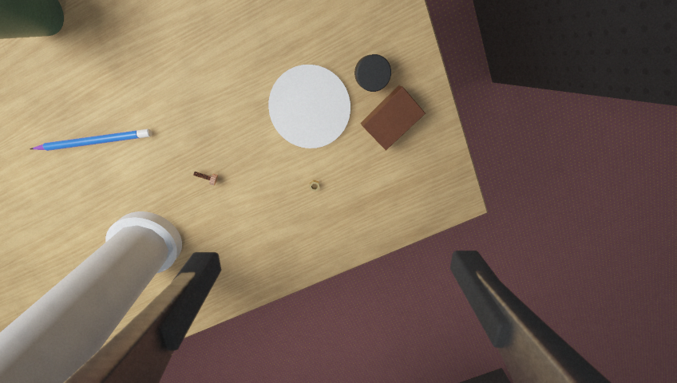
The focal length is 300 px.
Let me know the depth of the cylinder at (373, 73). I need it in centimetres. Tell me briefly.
Approximately 33.2 centimeters.
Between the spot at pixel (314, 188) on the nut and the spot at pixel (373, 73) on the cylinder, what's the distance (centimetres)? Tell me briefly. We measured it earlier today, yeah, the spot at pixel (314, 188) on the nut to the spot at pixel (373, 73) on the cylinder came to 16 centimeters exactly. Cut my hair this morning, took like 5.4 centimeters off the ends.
The answer is 16 centimeters.
